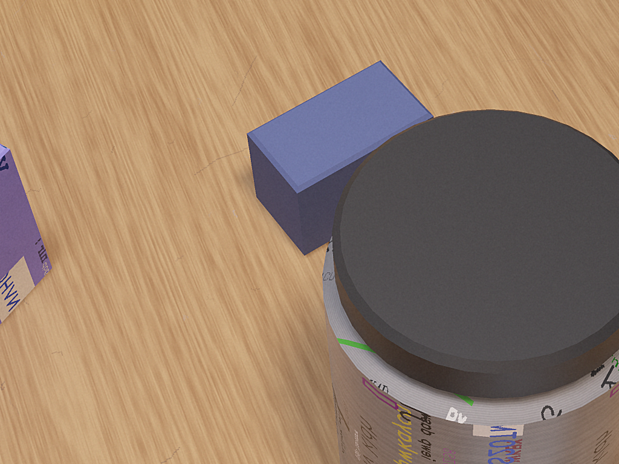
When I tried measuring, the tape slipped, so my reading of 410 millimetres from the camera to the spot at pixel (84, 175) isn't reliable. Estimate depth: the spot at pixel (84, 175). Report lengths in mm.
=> 520 millimetres
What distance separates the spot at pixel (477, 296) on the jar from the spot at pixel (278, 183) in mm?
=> 142 millimetres
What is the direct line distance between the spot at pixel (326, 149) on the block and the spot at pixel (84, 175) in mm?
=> 93 millimetres
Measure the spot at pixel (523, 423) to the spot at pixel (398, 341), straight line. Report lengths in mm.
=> 35 millimetres
